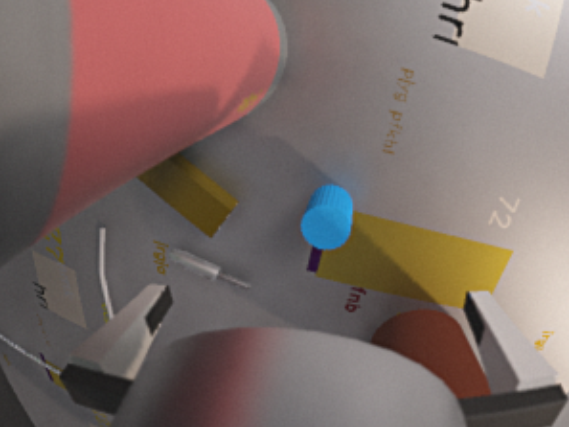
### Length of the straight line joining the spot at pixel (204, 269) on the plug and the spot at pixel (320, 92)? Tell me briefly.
10.7 centimeters or so.

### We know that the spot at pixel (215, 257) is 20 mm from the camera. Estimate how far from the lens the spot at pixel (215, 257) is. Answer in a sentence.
Roughly 19.6 centimeters. The 20 mm figure must have the wrong number or unit.

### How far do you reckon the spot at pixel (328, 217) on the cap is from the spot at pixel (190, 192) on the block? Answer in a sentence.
That's roughly 6.7 centimeters.

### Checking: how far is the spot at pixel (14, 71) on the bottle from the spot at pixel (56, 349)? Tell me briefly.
Estimated: 34.6 centimeters.

